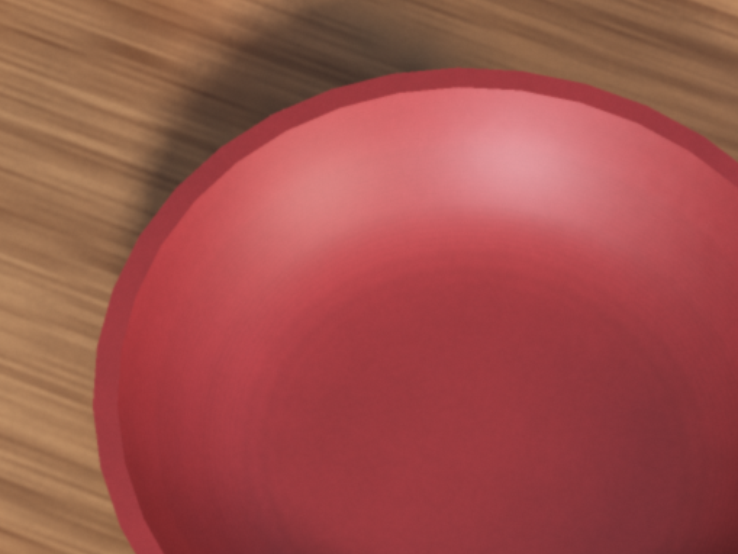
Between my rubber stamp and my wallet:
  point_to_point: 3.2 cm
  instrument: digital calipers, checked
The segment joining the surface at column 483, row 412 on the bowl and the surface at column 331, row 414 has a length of 1.9 cm.
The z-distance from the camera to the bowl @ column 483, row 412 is 50.9 cm.
